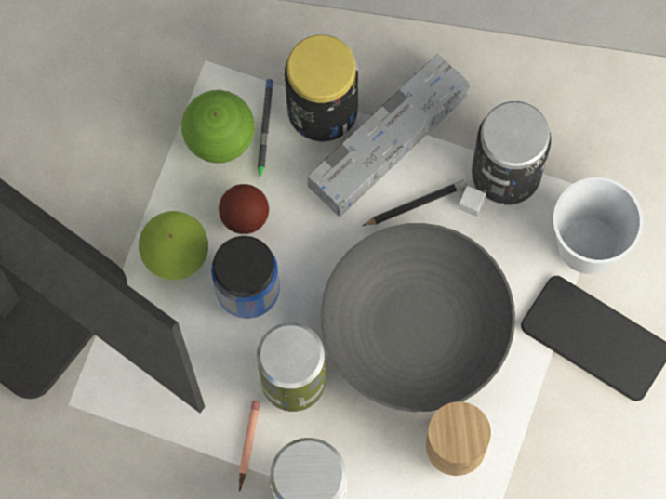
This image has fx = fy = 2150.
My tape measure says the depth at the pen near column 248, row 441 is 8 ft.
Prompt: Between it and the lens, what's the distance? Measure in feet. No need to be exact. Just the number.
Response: 8

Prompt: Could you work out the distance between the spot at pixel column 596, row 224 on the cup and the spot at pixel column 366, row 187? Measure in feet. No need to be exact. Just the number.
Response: 1

